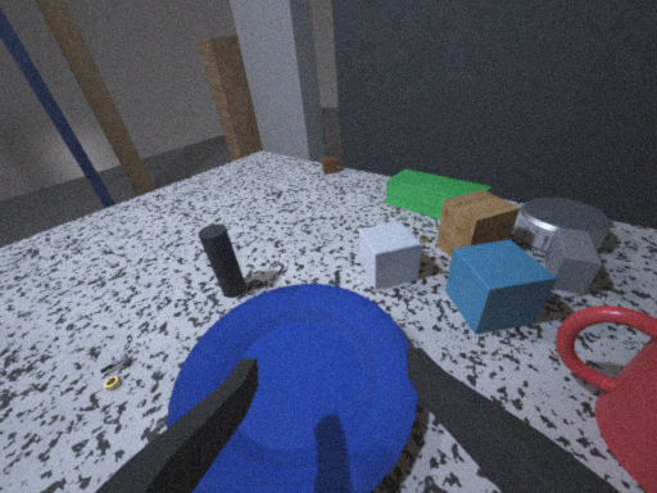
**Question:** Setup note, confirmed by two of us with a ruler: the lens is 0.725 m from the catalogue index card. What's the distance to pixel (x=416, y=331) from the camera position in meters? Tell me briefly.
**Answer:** The depth of pixel (x=416, y=331) is 0.253 m.

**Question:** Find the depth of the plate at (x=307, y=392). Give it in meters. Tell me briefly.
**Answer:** The camera sees the plate at (x=307, y=392) at a depth of 0.213 m.

